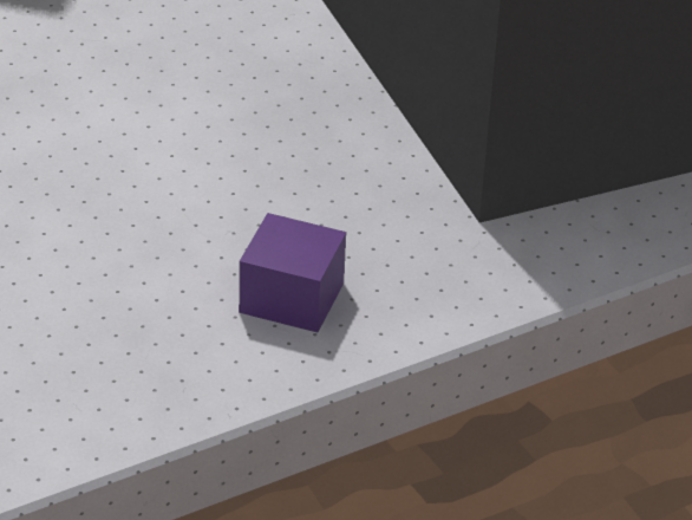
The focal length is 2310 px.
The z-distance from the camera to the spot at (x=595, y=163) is 804 mm.
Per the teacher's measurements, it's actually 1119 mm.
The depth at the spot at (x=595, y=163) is 1119 mm.
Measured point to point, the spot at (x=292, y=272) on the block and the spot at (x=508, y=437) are 1263 mm apart.
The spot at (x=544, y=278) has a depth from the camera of 1084 mm.
